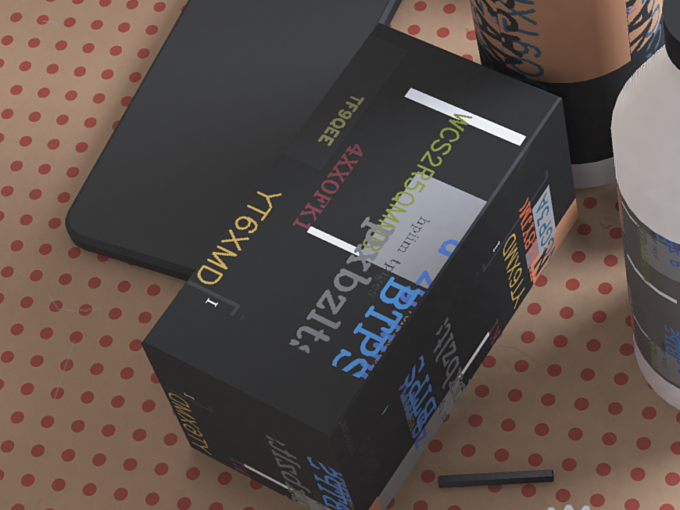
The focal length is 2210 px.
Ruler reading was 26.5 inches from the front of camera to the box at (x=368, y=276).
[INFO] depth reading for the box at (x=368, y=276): 26.5 inches
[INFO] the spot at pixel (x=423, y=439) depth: 28.1 inches
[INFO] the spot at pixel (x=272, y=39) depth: 31.9 inches
